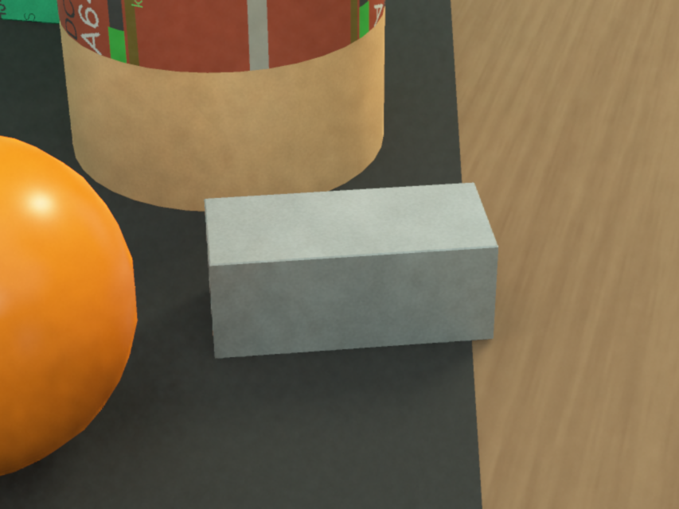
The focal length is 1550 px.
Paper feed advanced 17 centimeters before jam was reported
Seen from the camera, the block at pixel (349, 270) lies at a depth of 34.2 centimeters.
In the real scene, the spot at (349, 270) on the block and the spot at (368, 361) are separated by 2.3 centimeters, point to point.
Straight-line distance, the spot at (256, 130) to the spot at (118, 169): 4.1 centimeters.
